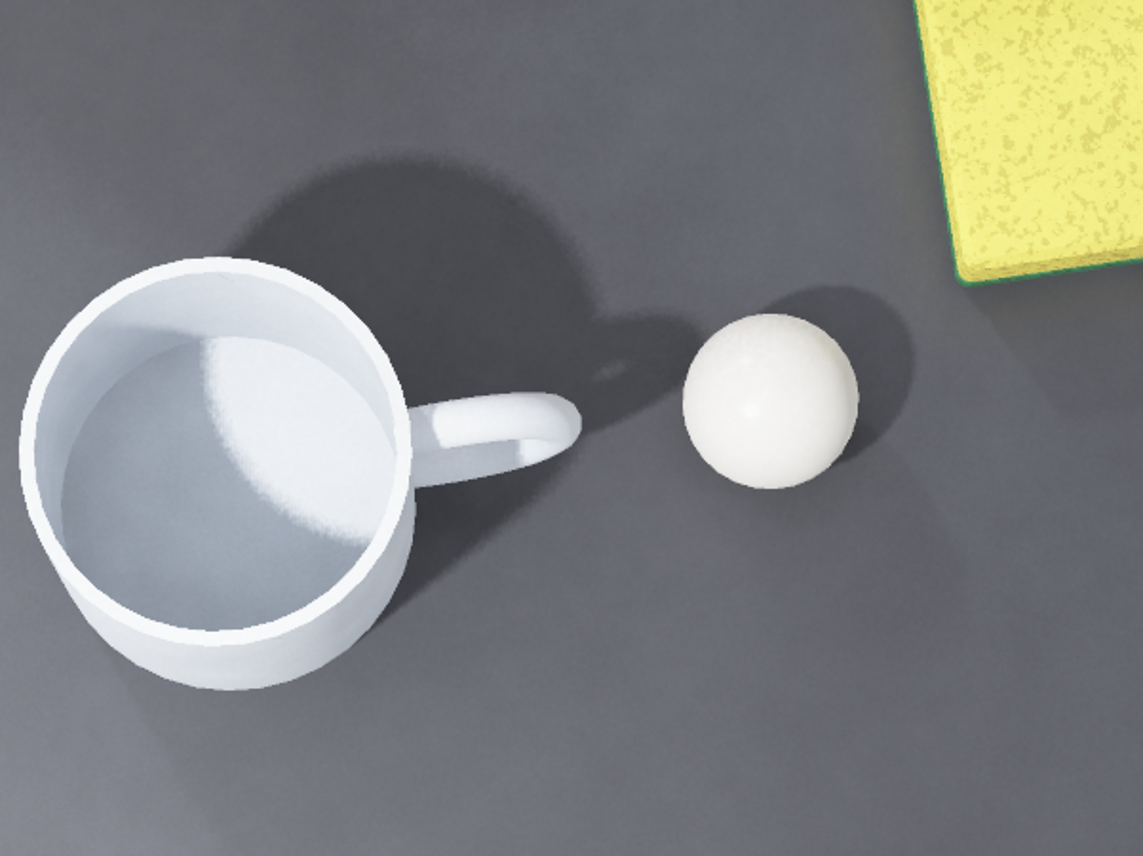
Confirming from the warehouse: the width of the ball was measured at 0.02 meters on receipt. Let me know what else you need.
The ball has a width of 0.02 meters.
